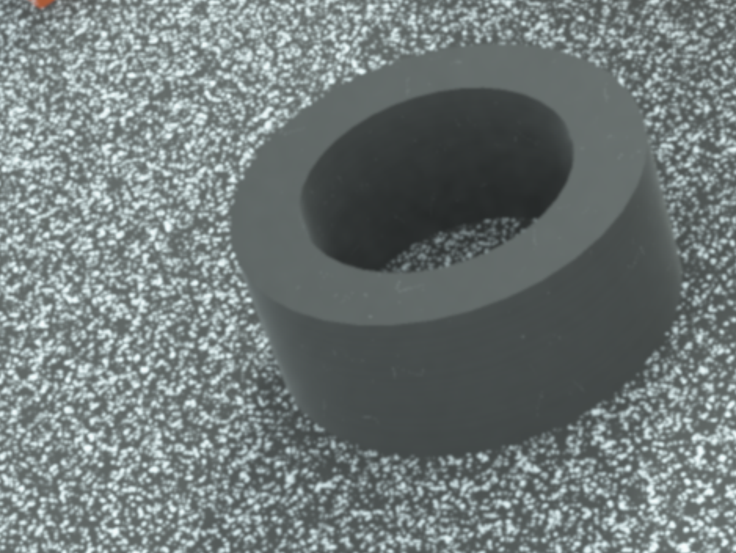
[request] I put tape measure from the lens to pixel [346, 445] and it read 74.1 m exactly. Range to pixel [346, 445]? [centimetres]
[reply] 74.1 m can't be right. It looks like about 74.1 cm.
